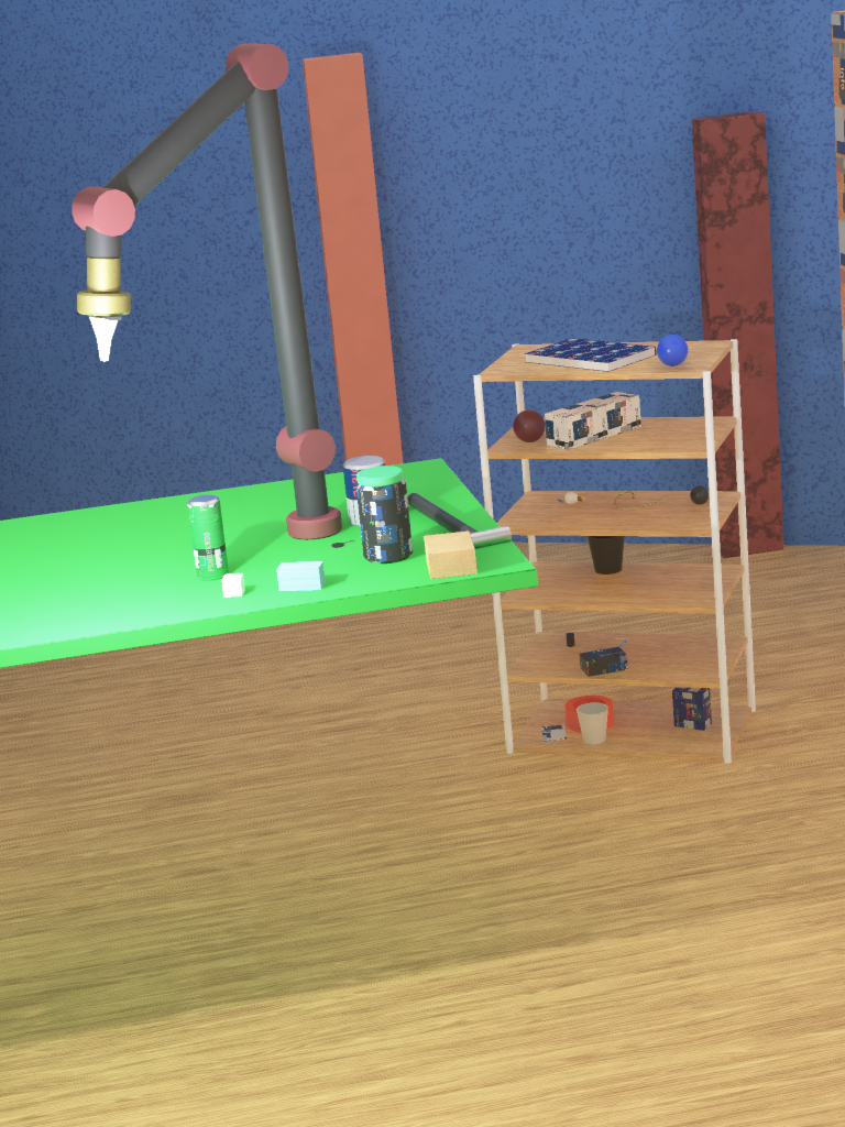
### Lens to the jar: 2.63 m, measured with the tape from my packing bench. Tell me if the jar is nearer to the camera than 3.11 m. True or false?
True

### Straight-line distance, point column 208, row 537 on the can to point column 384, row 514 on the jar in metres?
~0.22 m

